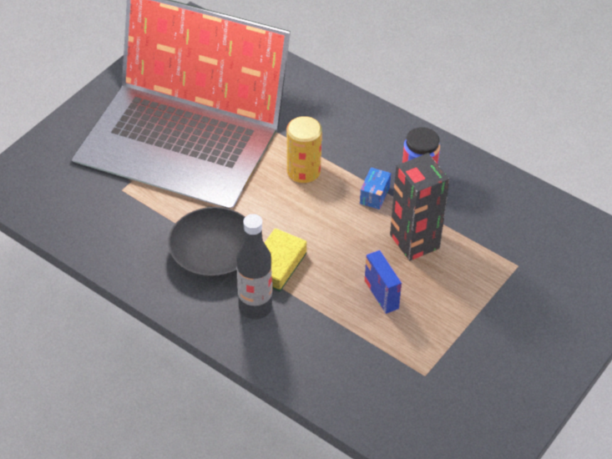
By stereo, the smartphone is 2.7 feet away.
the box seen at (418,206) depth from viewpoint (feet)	7.6
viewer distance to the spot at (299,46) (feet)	12.7
